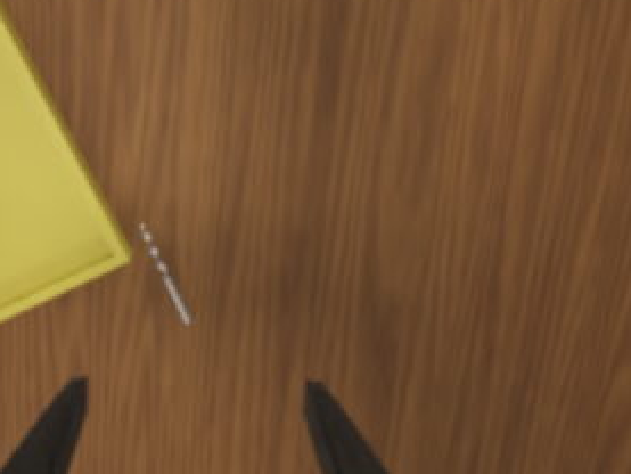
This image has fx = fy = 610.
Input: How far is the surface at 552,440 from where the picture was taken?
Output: About 13.5 inches
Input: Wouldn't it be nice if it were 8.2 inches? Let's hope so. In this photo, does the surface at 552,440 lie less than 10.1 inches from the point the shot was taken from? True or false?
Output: False
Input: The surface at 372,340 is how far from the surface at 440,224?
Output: About 2.6 inches
